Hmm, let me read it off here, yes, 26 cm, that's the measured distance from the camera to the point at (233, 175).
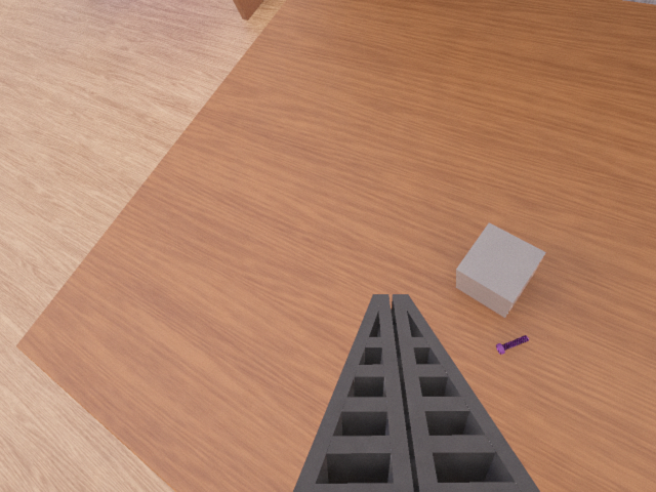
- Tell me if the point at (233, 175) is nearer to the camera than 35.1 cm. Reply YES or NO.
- YES.
